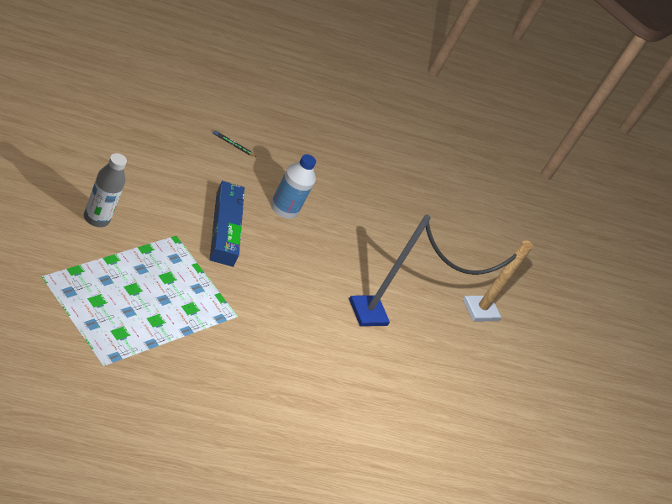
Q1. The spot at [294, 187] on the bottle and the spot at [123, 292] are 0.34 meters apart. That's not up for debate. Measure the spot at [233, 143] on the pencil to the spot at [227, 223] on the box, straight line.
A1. 0.21 meters.

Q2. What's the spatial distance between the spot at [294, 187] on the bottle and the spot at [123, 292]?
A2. 0.34 meters.

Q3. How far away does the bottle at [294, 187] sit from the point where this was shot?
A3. 2.03 meters.

